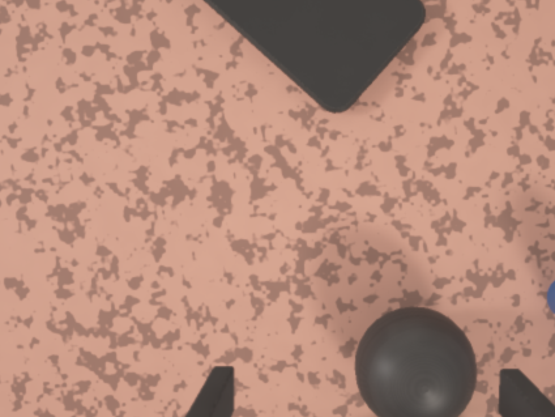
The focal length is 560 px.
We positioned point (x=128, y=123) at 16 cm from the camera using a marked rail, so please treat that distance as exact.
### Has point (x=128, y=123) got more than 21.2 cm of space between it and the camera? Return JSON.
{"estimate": false}

